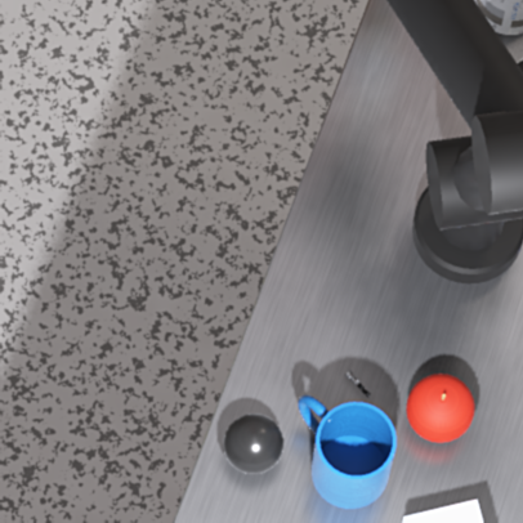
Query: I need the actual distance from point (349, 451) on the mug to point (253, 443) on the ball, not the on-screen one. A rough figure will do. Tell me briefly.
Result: Straight-line distance, point (349, 451) on the mug to point (253, 443) on the ball: 0.1 meters.
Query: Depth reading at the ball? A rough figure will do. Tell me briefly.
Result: The ball is at a depth of 2.7 meters.
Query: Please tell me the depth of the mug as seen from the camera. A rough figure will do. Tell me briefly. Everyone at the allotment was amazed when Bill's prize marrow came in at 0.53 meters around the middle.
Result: The camera sees the mug at a depth of 2.7 meters.
